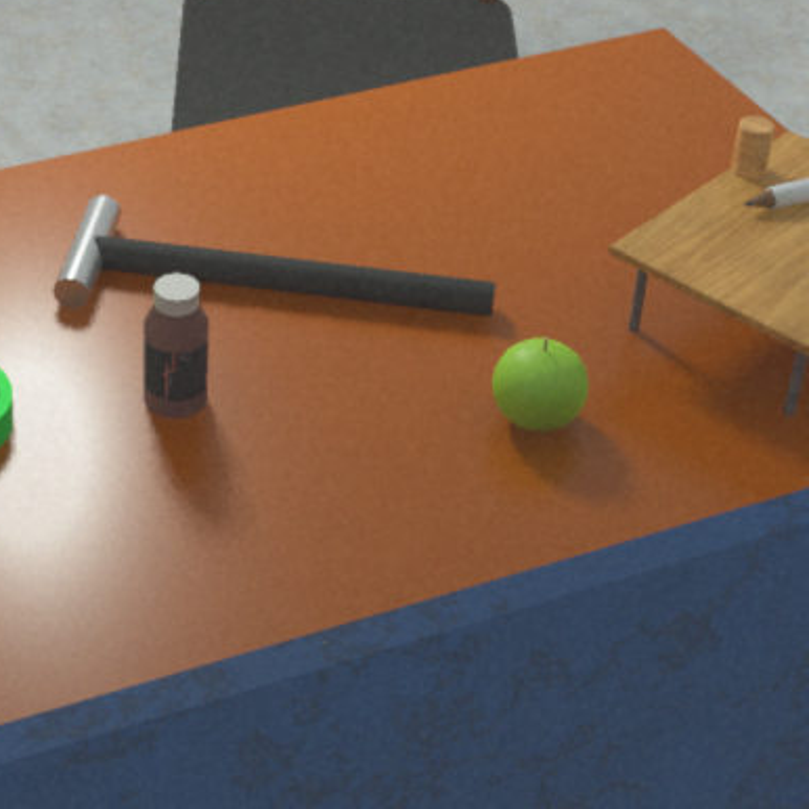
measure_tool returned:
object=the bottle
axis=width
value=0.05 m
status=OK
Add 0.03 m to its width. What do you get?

Going by the figure you gave, it's 0.08 m.

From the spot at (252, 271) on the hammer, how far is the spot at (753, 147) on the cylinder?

0.44 m

